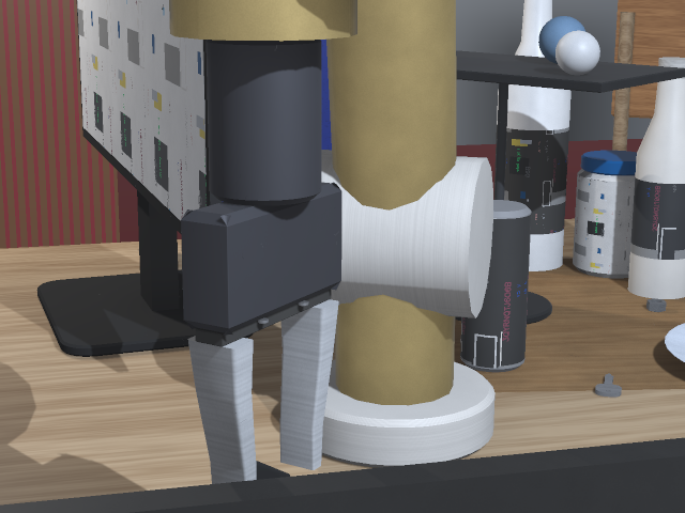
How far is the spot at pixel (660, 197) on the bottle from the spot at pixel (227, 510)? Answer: about 30.4 inches
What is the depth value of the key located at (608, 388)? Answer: about 38.5 inches
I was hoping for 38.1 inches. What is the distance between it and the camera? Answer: about 38.5 inches
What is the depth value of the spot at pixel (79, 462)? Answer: about 33.3 inches
